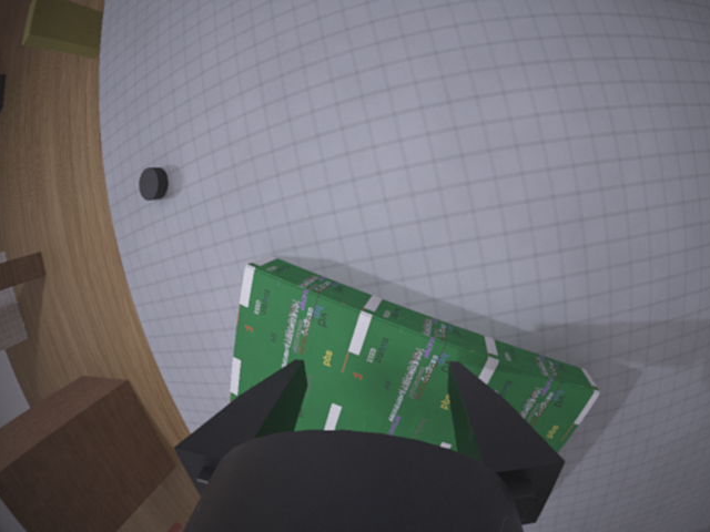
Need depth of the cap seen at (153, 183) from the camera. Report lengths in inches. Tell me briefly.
Maybe 8.5 inches.
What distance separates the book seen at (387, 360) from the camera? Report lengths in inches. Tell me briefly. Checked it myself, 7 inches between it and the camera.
The depth is 7 inches.
